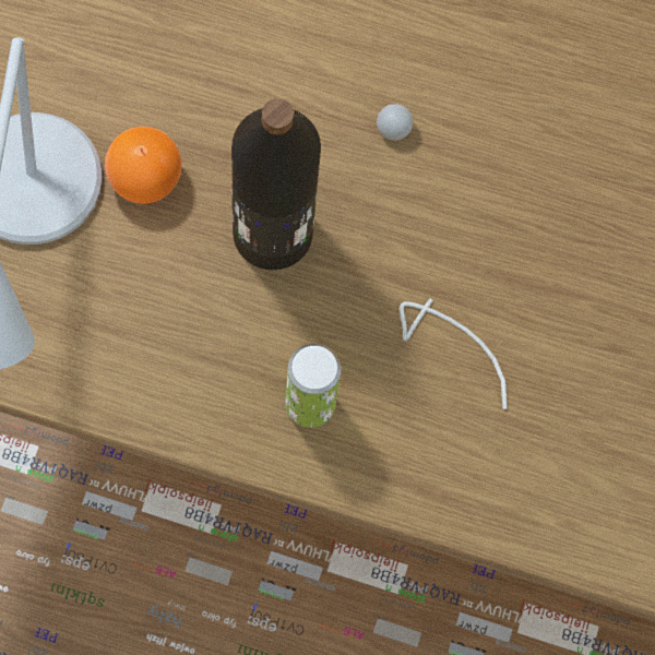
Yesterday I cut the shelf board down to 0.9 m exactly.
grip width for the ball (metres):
0.04
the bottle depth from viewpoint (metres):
1.91
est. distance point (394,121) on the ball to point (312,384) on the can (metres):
0.36
